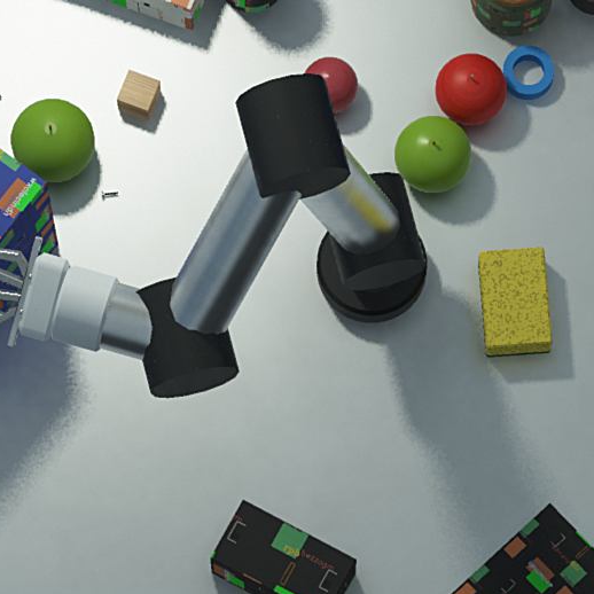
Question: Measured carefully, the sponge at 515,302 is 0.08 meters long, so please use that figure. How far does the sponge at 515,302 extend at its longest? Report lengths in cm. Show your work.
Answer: True size = 8.0 cm (your figure)
So the length is 8.0 cm.
